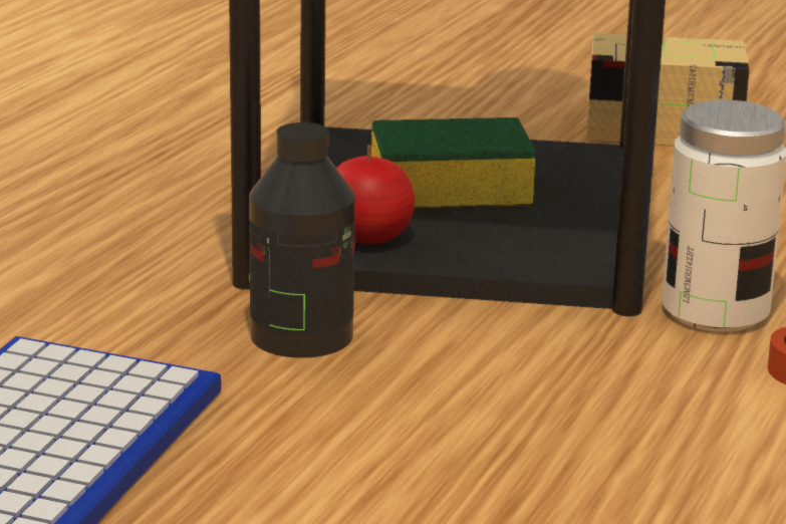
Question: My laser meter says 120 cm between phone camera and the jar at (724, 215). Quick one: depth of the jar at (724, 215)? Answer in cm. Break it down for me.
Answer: Depth: about 120.0 cm (your figure)
There's nothing to calculate: the depth is 120.0 cm.
